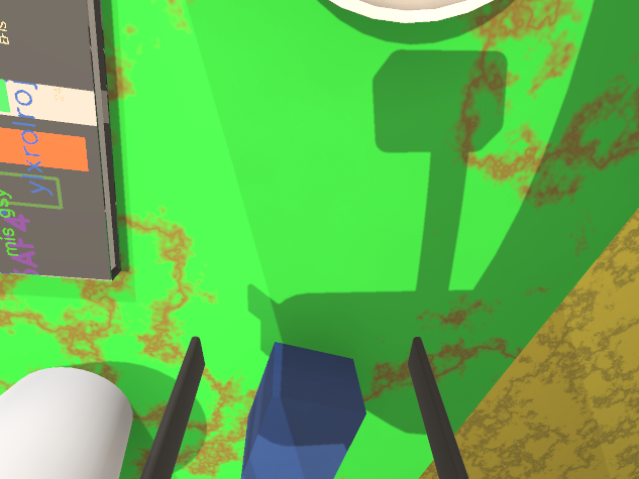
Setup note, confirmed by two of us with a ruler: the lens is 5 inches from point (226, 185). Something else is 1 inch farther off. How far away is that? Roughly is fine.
6 inches
